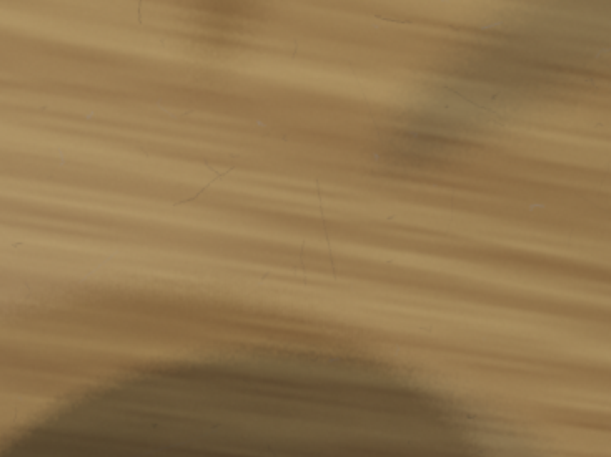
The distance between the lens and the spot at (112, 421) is 17.3 cm.
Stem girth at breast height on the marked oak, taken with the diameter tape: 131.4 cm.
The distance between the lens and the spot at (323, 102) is 16.3 cm.
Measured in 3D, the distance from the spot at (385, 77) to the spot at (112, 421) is 9.8 cm.
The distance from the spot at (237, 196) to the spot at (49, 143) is 4.1 cm.
